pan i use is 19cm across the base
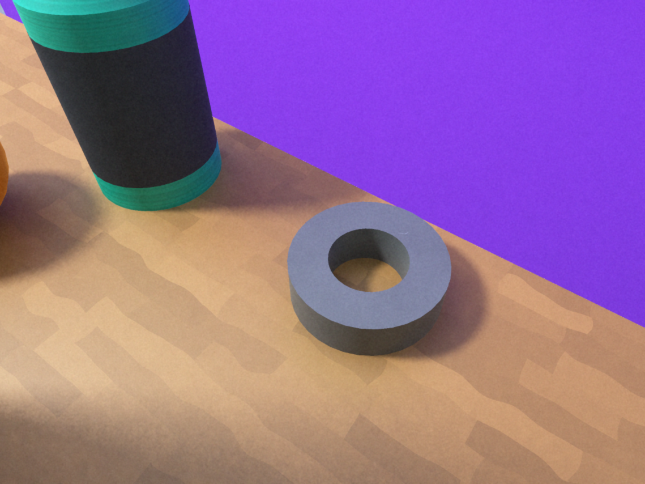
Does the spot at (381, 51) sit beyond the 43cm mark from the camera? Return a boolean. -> True
